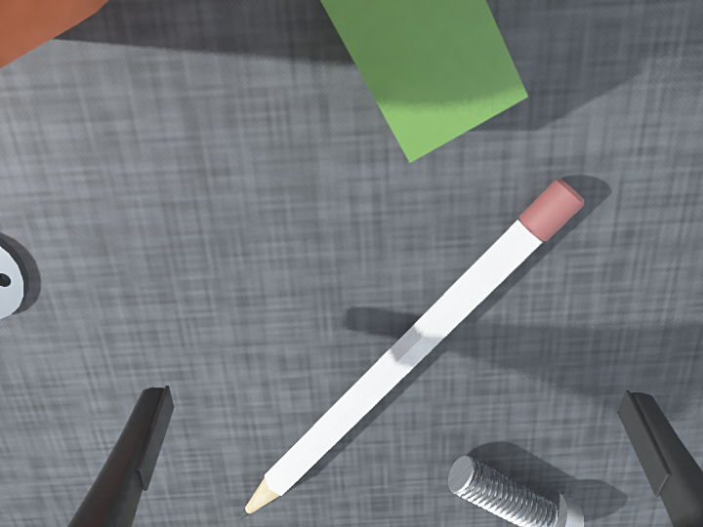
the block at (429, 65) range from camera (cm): 11
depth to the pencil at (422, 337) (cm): 15.6
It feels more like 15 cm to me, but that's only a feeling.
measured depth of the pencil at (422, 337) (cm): 15.6
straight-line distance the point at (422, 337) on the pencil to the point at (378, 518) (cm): 7.7
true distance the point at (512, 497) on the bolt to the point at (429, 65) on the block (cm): 12.9
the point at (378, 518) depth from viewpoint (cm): 19.6
